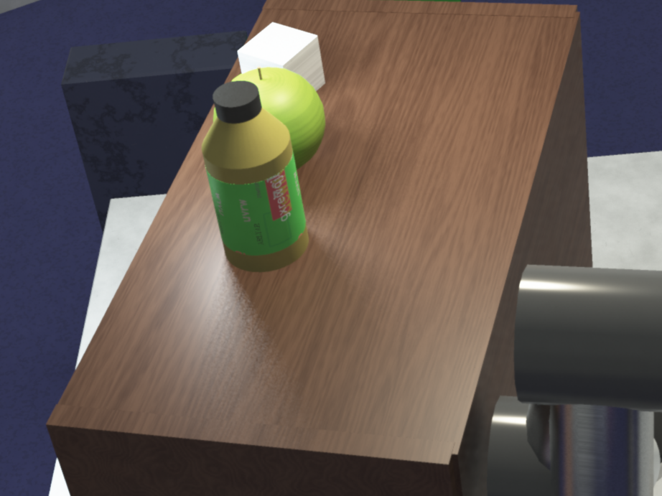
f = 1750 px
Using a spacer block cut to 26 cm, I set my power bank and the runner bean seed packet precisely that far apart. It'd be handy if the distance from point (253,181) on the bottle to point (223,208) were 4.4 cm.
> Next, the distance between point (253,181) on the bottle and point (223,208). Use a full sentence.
In the real scene, point (253,181) on the bottle and point (223,208) are separated by 3.6 cm, point to point.
